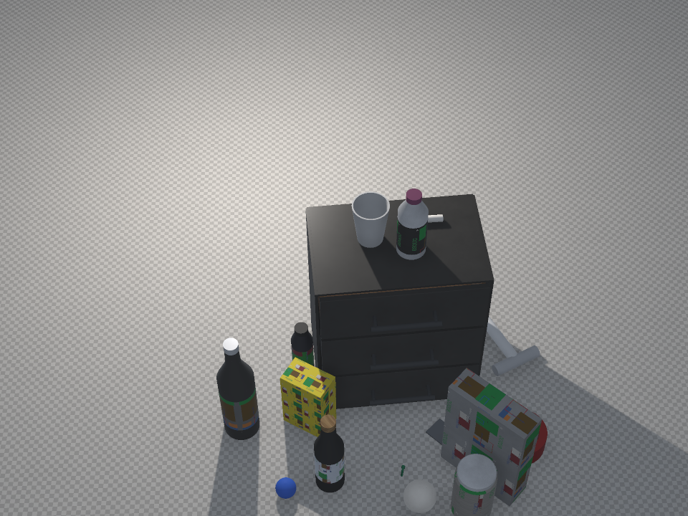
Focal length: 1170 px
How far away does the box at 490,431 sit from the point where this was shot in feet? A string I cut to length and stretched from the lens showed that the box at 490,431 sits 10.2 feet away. 10.2 feet
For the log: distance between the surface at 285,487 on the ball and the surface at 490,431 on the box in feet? 2 feet
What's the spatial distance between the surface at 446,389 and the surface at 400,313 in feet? 1.4 feet
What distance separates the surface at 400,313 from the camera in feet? 10.3 feet
